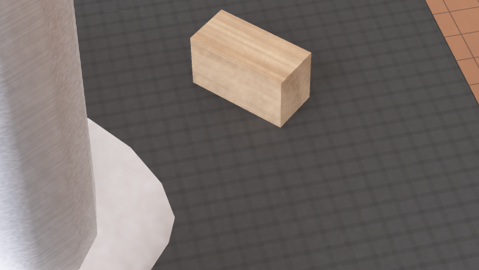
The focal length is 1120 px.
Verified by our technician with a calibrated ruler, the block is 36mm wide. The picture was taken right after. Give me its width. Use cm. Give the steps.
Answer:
Real size ≈ 3.6 cm (your figure)
There's nothing to calculate: the width is 3.6 cm.
